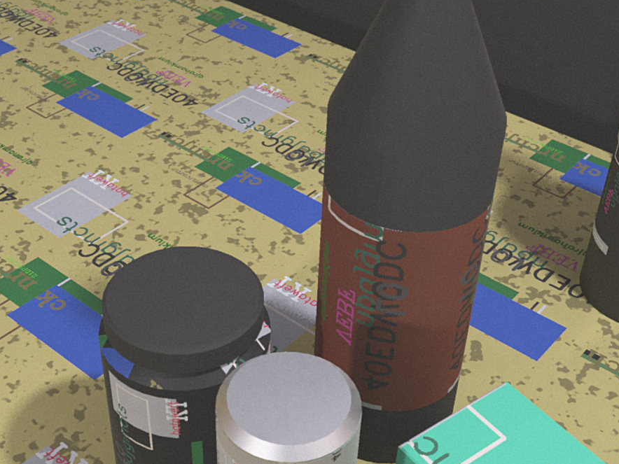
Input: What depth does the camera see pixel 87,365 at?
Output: roughly 535mm
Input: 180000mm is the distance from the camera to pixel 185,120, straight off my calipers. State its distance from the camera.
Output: Roughly 747mm. The 180000mm figure must have the wrong number or unit.
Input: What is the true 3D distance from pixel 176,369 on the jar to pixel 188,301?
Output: roughly 32mm
